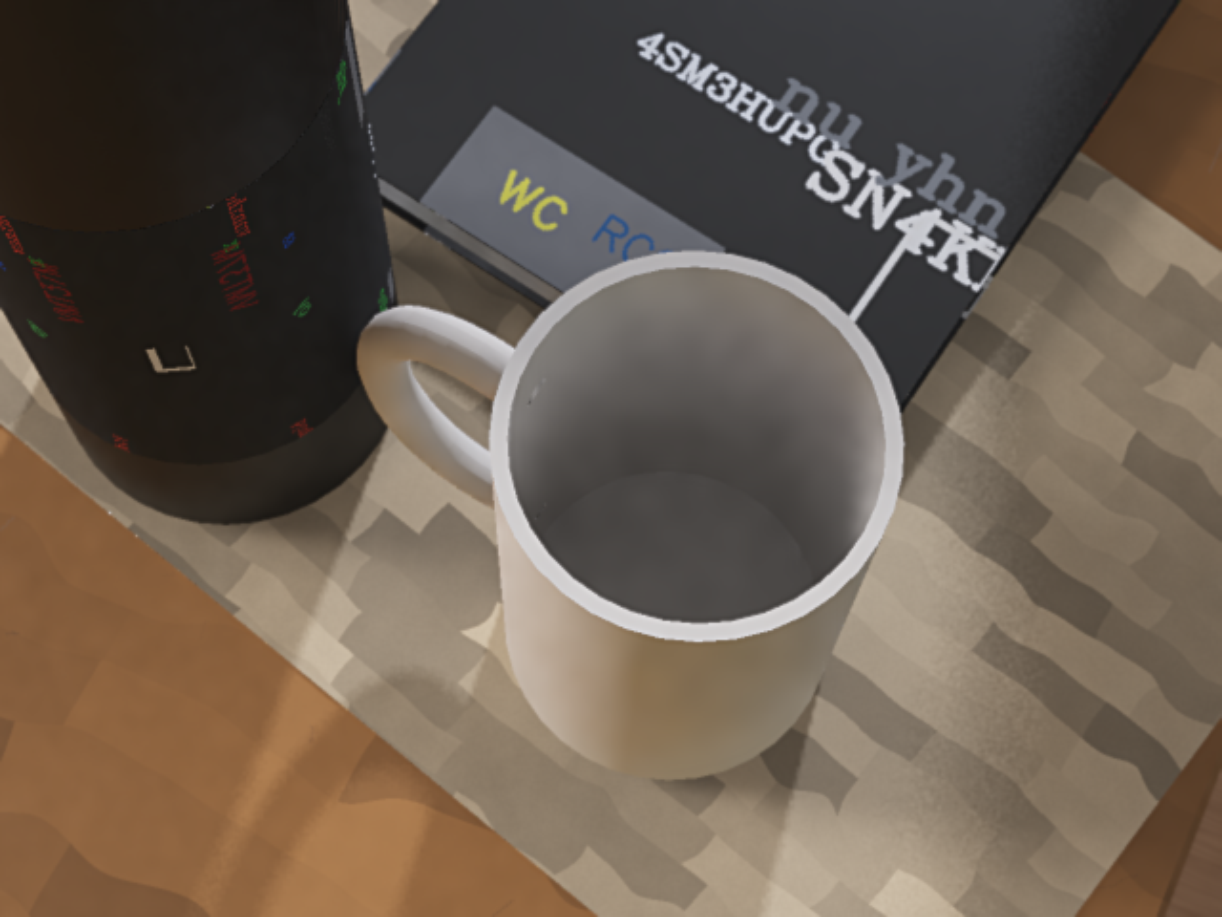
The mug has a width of 0.078 m.
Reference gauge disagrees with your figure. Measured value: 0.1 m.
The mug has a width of 0.1 m.
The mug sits 0.647 m from the camera.
